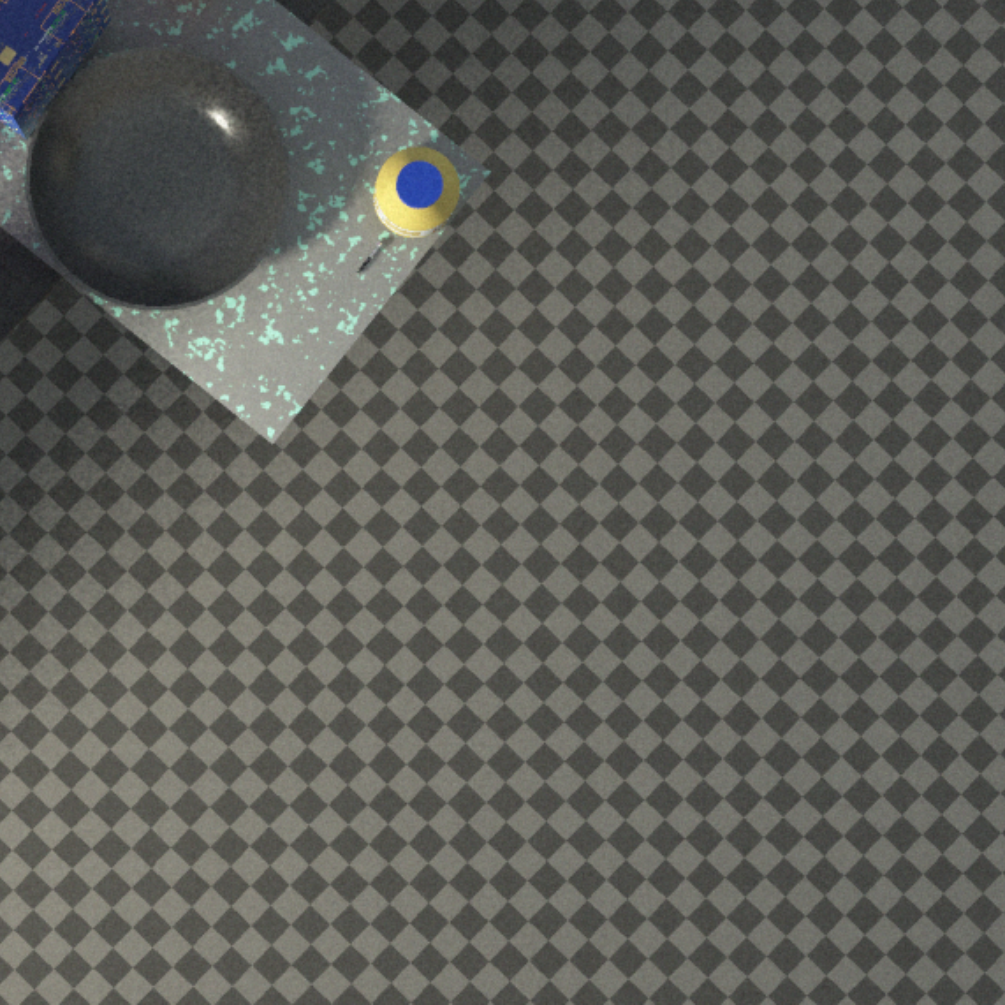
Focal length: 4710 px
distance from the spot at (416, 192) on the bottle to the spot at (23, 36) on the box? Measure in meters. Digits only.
0.27
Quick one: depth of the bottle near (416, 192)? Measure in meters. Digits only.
3.01
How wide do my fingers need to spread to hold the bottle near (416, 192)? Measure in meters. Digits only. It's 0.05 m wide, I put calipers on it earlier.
0.05
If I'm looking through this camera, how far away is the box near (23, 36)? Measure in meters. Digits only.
2.78
